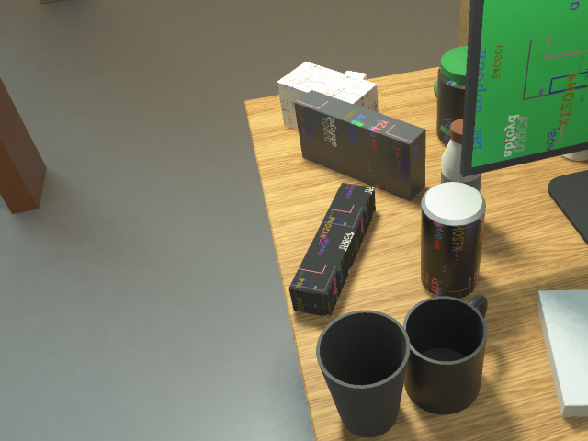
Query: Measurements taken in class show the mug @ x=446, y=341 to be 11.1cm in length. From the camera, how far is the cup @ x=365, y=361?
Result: 60.4cm
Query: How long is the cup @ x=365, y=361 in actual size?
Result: 11.3cm
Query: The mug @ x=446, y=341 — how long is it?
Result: 11.1cm
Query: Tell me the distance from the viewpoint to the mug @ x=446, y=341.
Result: 64.6cm
